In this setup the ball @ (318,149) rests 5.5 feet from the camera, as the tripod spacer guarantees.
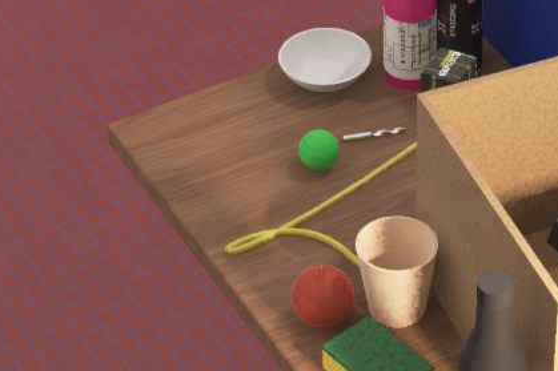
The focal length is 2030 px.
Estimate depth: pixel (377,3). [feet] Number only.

9.3

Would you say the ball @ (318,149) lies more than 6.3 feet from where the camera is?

No.

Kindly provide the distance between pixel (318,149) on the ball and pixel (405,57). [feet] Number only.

0.4

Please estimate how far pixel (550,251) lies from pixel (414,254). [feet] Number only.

0.4

